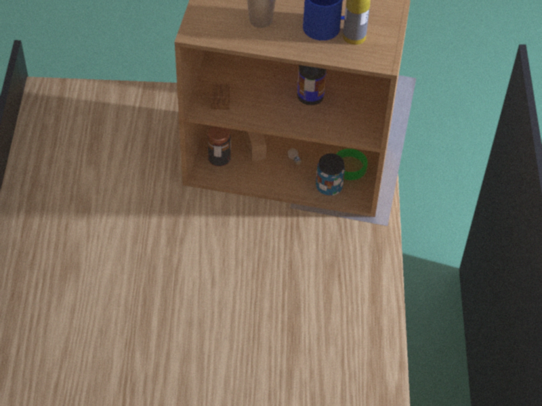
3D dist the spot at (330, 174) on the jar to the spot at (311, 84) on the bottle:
0.27 meters
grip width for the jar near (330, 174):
0.07 meters
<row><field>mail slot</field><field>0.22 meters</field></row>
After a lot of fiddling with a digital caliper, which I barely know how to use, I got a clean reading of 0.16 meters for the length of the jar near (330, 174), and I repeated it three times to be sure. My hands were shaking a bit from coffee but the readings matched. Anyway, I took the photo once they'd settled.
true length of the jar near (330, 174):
0.16 meters
